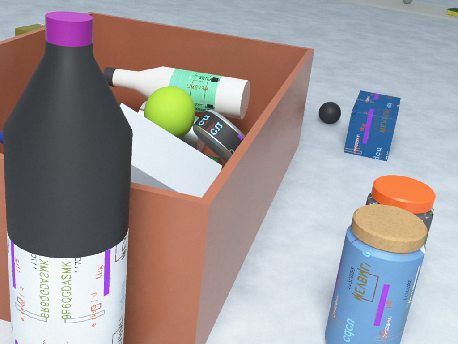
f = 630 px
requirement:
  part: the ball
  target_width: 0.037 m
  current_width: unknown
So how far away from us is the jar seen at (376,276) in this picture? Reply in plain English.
0.549 m.
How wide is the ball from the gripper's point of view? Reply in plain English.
My estimate is 0.042 m.
